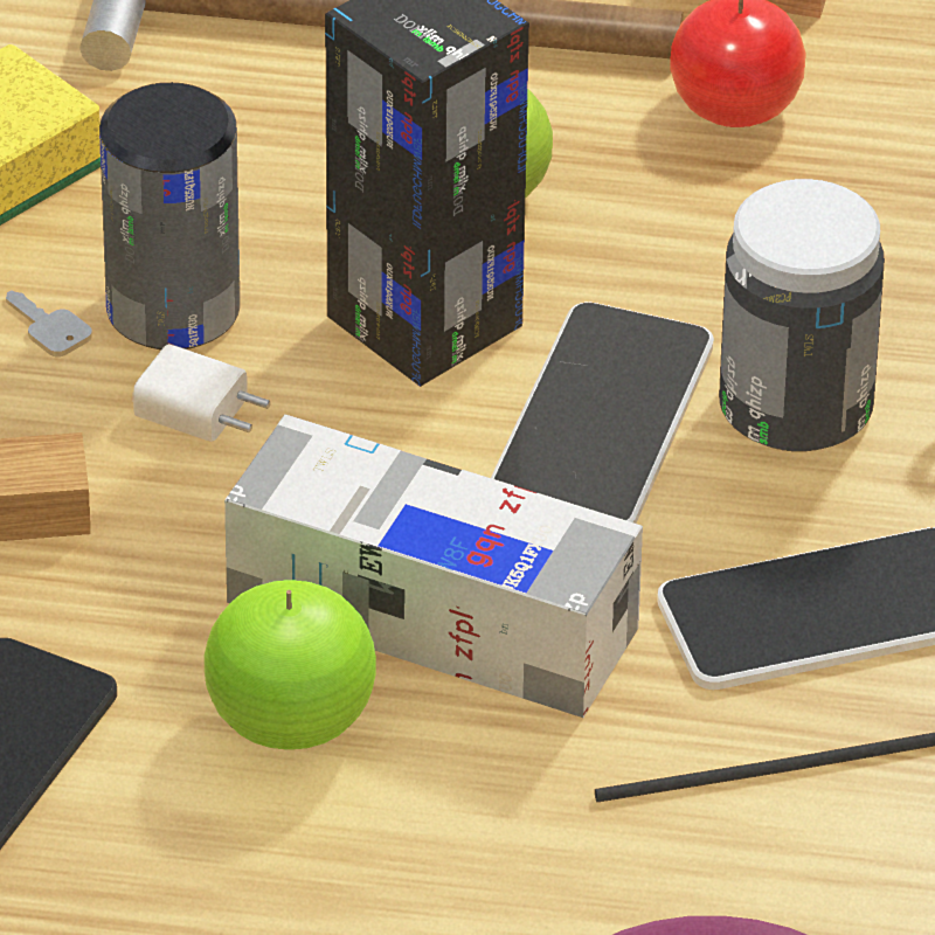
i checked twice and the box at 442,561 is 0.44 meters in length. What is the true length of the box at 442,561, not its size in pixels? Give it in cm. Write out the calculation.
True size ≈ 44.0 cm, as given
There's nothing to calculate: the length is 44.0 cm.
